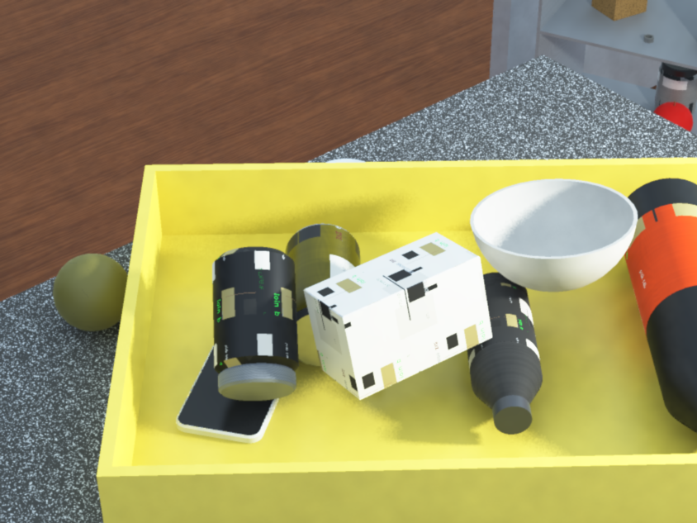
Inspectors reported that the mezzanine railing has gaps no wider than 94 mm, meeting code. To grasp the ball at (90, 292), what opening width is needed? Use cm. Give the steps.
Depth ≈ 128.7 cm
Edges: (54, 286), (124, 297)
Size in pixels = √((124 - 54)² + (297 - 286)²) = 71 px
Focal length ≈ 1520 px
Physical size = depth × size in pixels / focal length = 128.7 × 71 / 1520 = 6.0 cm
